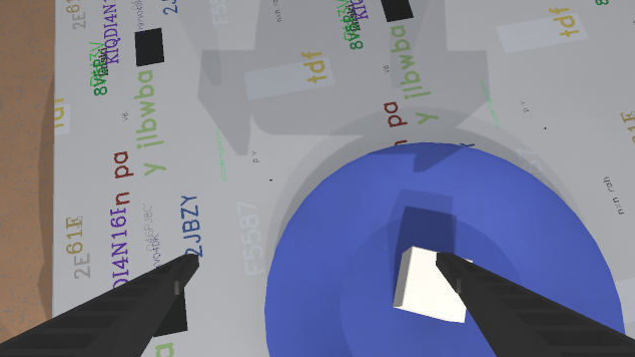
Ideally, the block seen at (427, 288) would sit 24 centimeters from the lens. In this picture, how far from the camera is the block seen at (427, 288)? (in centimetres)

19 centimeters

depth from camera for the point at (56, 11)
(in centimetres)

28.4 centimeters

